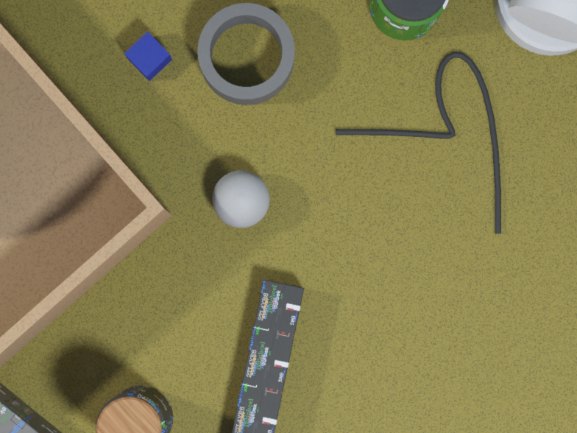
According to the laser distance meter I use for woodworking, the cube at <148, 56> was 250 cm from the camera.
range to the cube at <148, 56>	250 cm.
